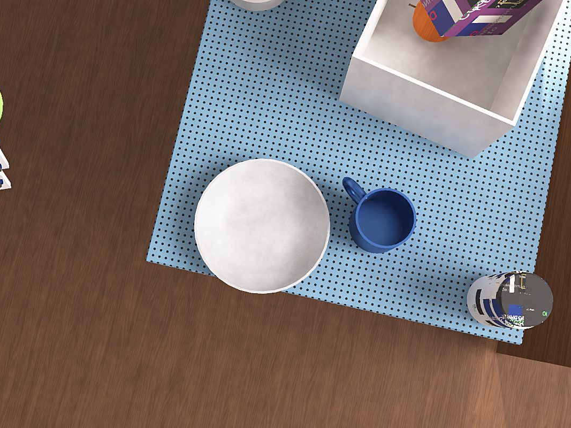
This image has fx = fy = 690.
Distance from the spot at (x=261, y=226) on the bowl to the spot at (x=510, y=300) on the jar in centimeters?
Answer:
33
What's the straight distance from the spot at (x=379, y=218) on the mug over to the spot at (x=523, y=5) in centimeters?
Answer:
32.4
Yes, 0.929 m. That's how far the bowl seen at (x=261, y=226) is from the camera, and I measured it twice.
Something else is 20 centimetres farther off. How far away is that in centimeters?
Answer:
112.9
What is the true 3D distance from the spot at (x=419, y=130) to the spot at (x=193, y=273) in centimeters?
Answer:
93.7
